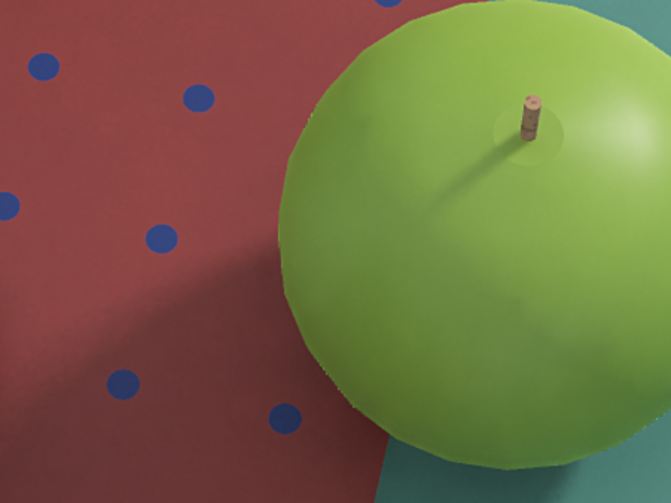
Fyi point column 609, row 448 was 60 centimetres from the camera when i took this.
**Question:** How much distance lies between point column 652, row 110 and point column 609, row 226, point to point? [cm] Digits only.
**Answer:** 2.2

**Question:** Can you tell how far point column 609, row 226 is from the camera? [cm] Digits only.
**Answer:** 56.8

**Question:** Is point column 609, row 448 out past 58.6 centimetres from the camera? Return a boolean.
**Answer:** true

